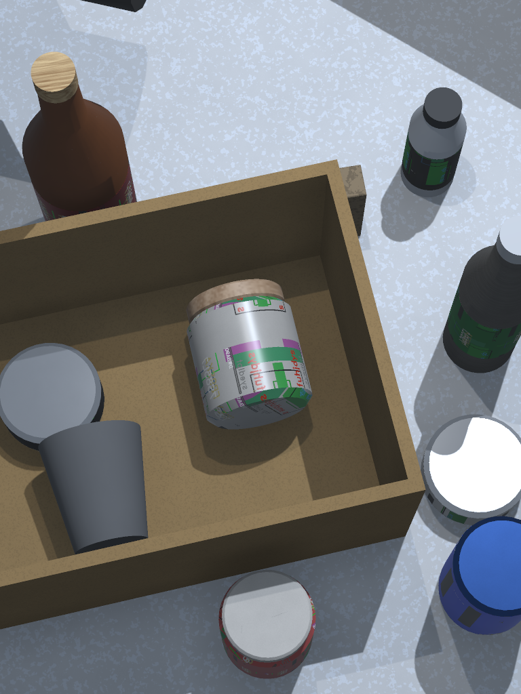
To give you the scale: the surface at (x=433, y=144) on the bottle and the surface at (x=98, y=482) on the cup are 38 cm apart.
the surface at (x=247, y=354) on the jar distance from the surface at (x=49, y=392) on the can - 16.9 cm
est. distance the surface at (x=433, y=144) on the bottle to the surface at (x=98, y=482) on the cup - 38 cm
